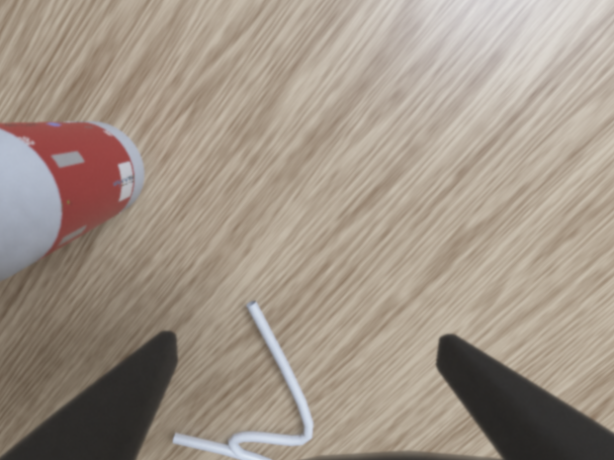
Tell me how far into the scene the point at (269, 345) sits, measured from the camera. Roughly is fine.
24 cm

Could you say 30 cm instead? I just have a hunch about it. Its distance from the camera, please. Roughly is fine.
24 cm

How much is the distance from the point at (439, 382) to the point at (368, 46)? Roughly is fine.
20 cm

